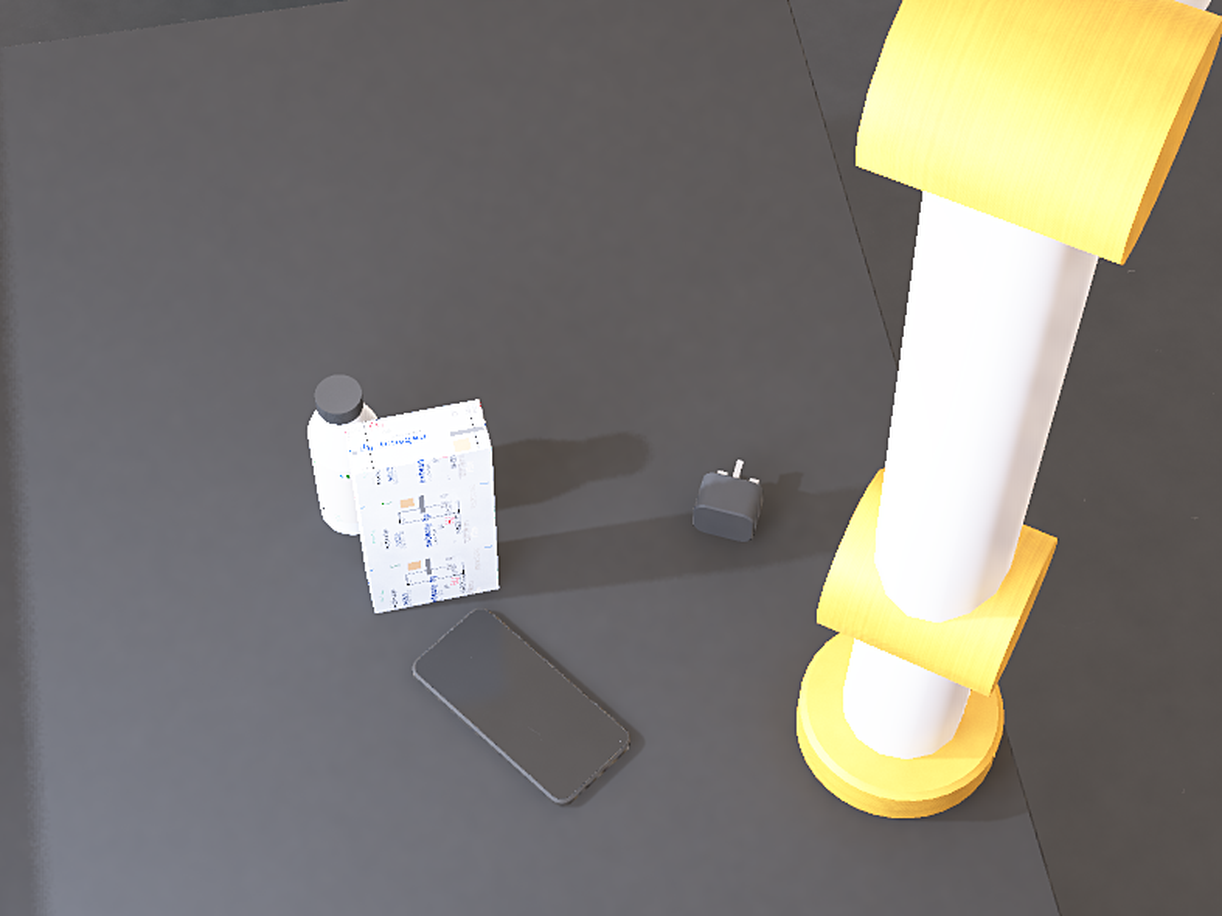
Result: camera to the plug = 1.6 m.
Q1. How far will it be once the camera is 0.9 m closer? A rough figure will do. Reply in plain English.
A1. That would be 0.7 m.

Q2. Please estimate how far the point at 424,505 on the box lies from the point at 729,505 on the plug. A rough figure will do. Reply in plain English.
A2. Measured point to point, the point at 424,505 on the box and the point at 729,505 on the plug are 0.2 m apart.

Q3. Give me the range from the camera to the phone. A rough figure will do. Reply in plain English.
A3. Measured from the camera, the phone is 1.6 m away.

